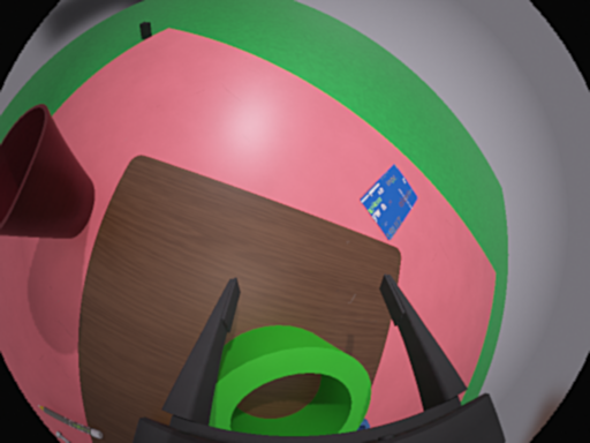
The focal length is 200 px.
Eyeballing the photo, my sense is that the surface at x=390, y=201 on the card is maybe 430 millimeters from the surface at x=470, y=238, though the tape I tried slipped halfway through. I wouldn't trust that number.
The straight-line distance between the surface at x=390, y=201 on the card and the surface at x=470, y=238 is 223 millimeters.
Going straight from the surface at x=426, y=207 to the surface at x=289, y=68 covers 1851 millimeters.
